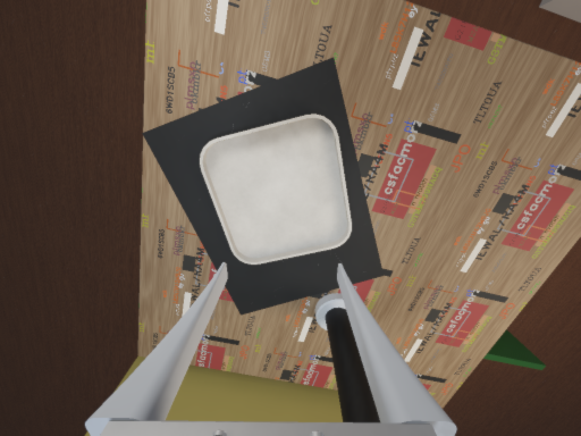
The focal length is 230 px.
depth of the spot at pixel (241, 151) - 37 cm
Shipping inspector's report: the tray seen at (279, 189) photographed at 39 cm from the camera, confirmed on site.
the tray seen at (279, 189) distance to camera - 39 cm
